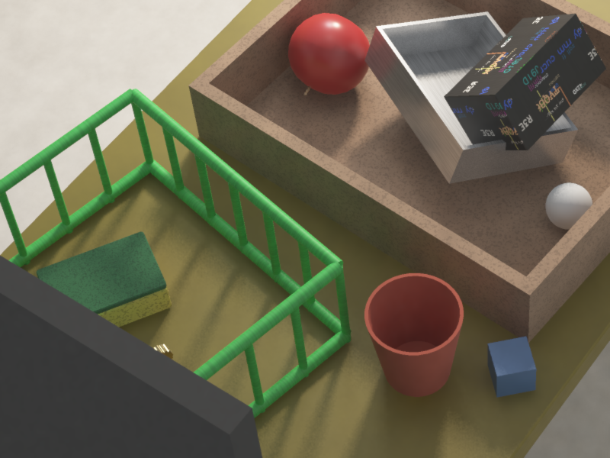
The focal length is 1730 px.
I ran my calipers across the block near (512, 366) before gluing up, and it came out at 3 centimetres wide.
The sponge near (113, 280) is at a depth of 121 centimetres.
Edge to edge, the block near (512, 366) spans 3 centimetres.
